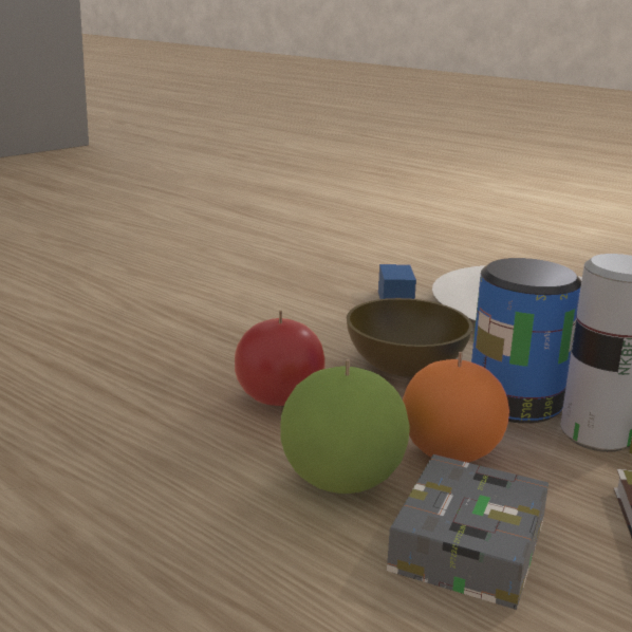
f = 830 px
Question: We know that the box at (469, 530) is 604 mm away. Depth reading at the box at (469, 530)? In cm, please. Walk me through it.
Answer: Depth ≈ 60.4 cm (given)
There's nothing to calculate: the depth is 60.4 cm.
